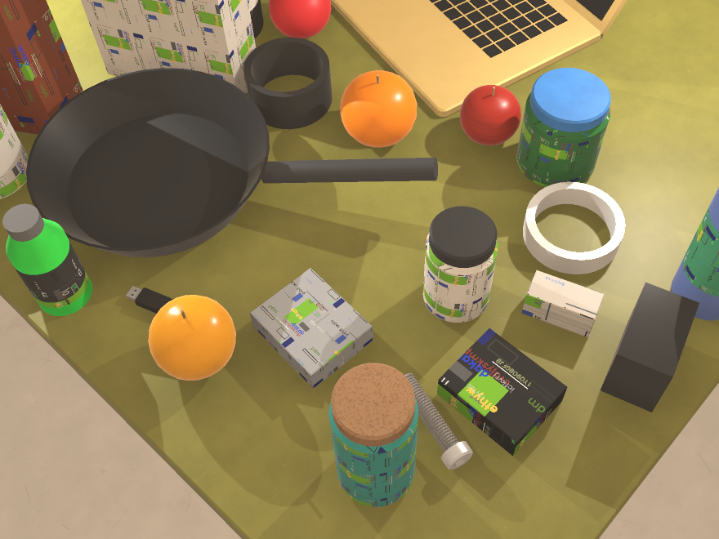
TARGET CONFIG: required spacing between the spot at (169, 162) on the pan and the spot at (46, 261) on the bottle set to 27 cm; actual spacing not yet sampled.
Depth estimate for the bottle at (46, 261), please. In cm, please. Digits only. 73.1
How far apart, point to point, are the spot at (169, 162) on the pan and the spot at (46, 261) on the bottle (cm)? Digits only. 20.5
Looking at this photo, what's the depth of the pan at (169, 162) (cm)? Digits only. 89.3
